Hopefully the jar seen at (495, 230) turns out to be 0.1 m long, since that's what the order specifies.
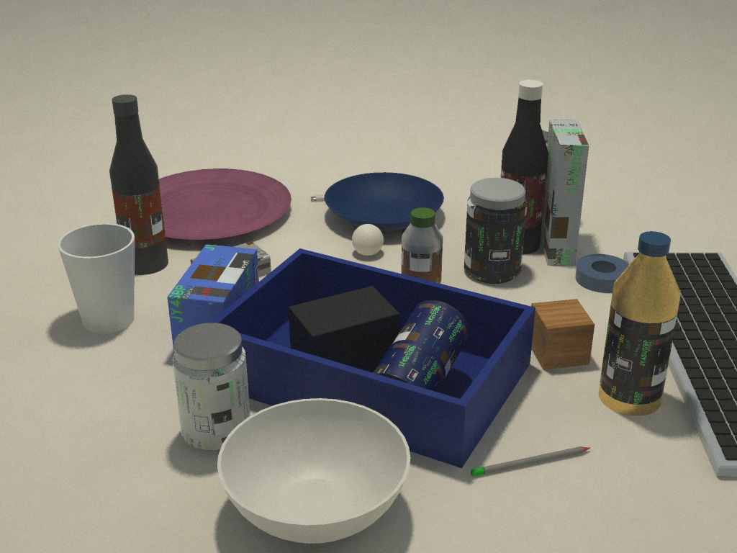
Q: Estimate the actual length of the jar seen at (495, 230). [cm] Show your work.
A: Depth ≈ 126.6 cm
Edges: (492, 283), (498, 178)
Size in the image = √((498 - 492)² + (283 - 178)²) = 105 px
Focal length ≈ 990 px
Physical size = depth × size in the image / focal length = 126.6 × 105 / 990 = 13.4 cm
